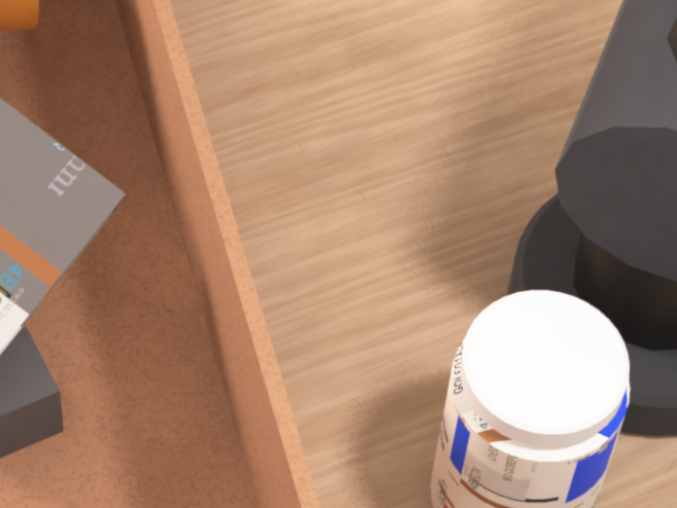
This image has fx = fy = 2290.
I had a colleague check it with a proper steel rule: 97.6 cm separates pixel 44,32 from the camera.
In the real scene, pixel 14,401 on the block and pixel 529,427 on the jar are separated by 19.8 cm, point to point.
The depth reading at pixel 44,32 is 97.6 cm.
